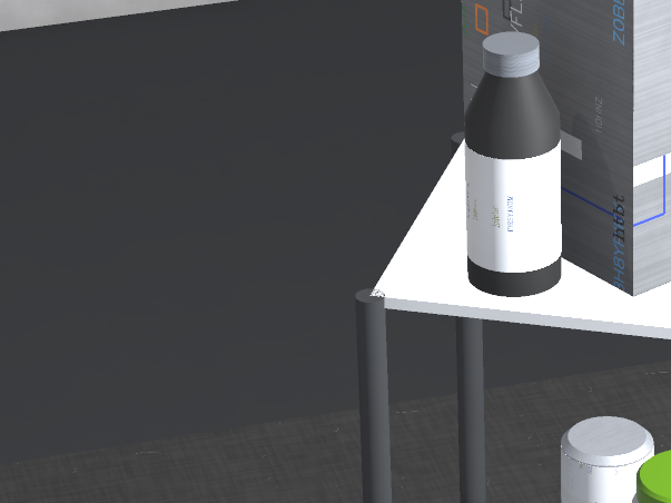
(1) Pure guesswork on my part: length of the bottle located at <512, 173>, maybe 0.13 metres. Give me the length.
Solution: 0.14 metres
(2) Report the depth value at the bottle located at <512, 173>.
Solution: 1.96 metres
